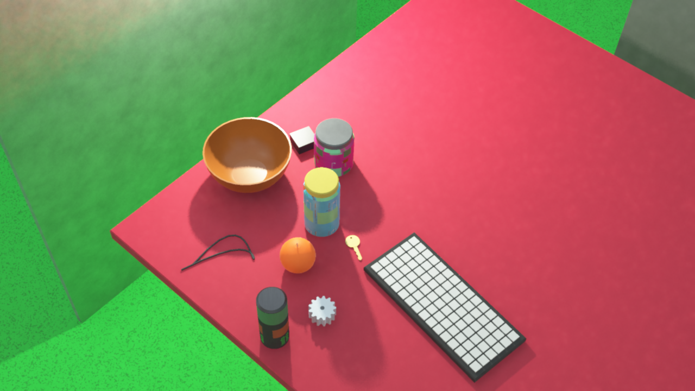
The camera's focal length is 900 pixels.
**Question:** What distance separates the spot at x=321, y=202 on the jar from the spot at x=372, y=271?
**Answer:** Somewhere around 0.17 metres.

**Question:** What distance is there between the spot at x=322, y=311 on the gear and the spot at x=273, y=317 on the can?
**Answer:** Straight line: 0.14 metres.

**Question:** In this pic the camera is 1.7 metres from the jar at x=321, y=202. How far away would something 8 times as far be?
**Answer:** It works out to 13.6 metres.

